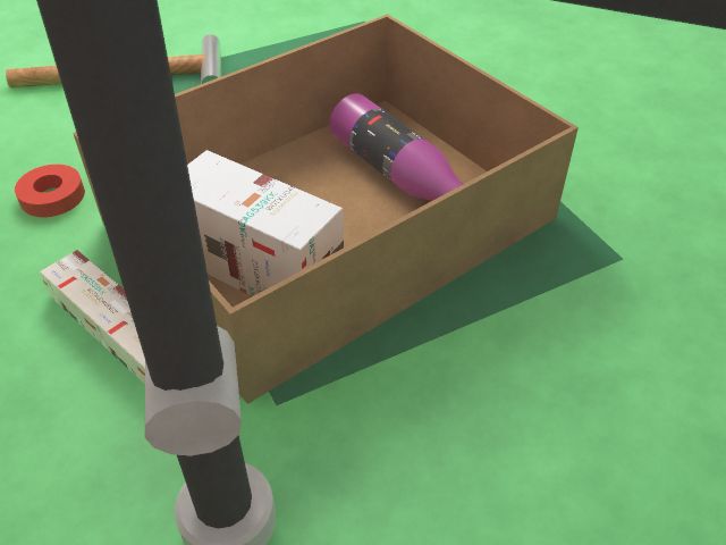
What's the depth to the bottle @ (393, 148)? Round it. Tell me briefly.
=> Relative to the camera, the bottle @ (393, 148) sits at a depth of 83cm.
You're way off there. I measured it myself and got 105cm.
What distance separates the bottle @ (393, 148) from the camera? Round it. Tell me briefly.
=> The z-distance from the camera to the bottle @ (393, 148) is 105cm.
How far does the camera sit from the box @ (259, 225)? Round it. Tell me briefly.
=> The box @ (259, 225) has a depth from the camera of 85cm.
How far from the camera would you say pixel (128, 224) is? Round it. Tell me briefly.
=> In camera coordinates, pixel (128, 224) has a depth of 42cm.
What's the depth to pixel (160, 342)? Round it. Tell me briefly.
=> The range from the camera to pixel (160, 342) is 50cm.
